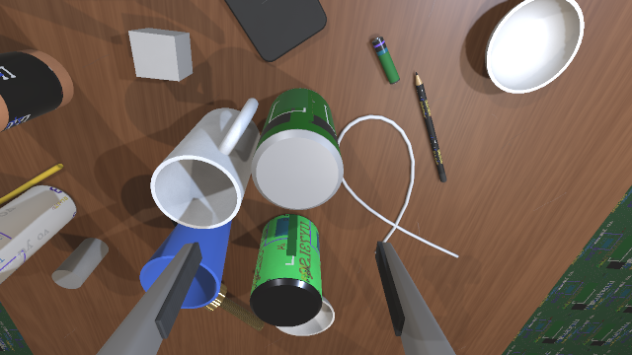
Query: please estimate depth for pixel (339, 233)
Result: about 396 mm
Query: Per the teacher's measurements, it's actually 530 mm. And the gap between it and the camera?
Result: 530 mm
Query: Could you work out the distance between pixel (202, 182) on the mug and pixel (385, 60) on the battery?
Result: about 282 mm
